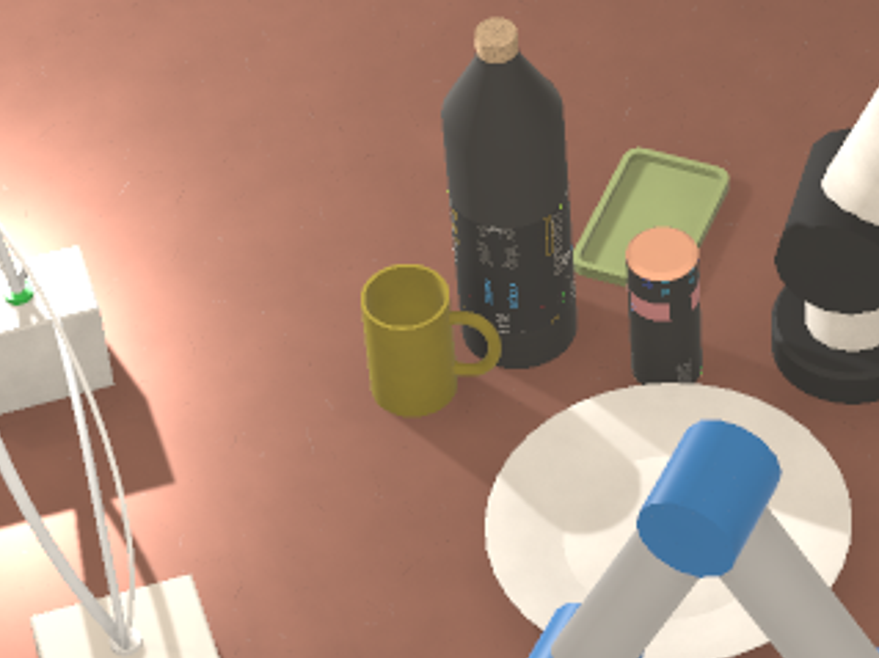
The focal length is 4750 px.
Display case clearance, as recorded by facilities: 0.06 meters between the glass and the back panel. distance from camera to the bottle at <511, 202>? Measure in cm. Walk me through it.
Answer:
Real size ≈ 8.4 cm
Endpoints: (449, 197), (565, 189)
Size in the image = √((565 − 449)² + (197 − 189)²) = 116 px
Distance = focal length × real size ÷ size in the image = 4750 × 8.4 ÷ 116 = 344.0 cm
